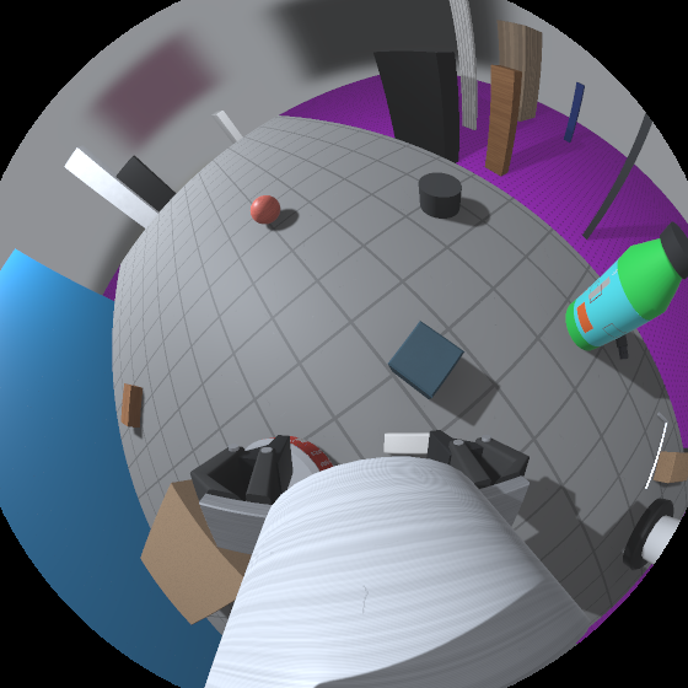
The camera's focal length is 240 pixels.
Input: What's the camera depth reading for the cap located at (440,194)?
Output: I'd estimate 18.1 cm.
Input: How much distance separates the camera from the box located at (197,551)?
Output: Roughly 11.7 cm from the viewpoint.
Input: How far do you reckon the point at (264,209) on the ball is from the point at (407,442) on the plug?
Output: 28.9 cm or so.
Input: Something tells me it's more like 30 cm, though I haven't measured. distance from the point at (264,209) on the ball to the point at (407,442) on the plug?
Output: 28.9 cm
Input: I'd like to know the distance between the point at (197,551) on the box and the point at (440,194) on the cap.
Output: Straight line: 38.9 cm.
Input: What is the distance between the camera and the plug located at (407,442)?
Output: The depth is 15.6 cm.
